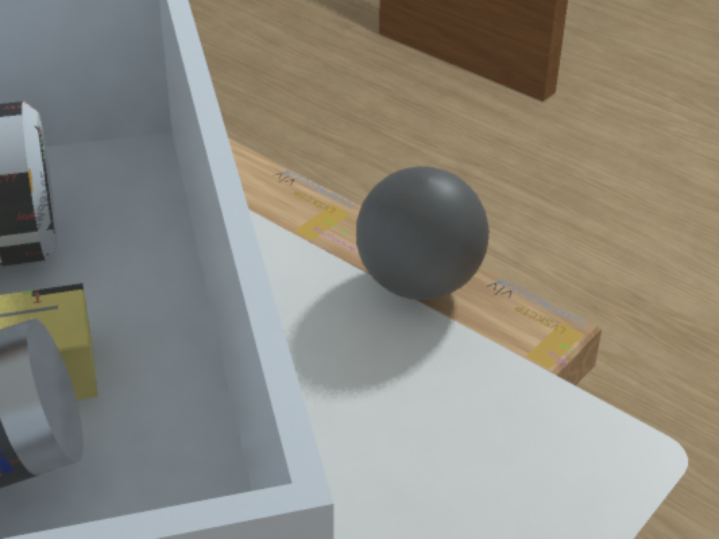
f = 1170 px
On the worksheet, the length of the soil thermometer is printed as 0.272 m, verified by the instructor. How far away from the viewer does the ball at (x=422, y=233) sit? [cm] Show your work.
True span ≈ 6.4 cm
Endpoints: (356, 233), (489, 233)
Apparent span = 489 - 356 = 133 px
Distance from the camera = focal length × true span / apparent span = 1170 × 6.4 / 133 = 56.3 cm
